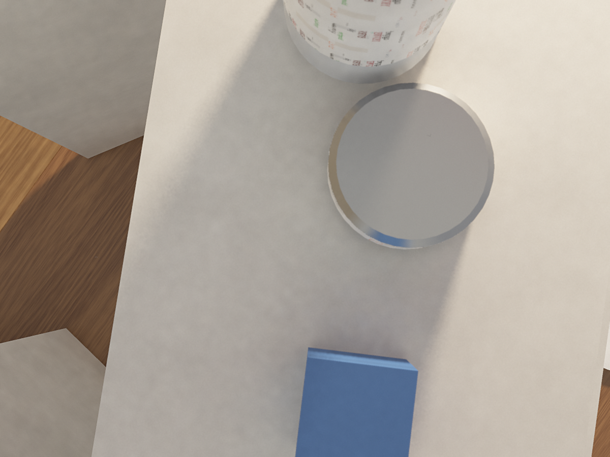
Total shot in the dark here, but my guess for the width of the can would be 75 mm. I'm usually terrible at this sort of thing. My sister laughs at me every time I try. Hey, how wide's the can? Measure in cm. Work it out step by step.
Distance ≈ 43.2 cm
Endpoints: (327, 166), (494, 166)
Size in pixels = 494 − 327 = 167 px
Focal length ≈ 850 px
Physical size = distance × size in pixels / focal length = 43.2 × 167 / 850 = 8.5 cm
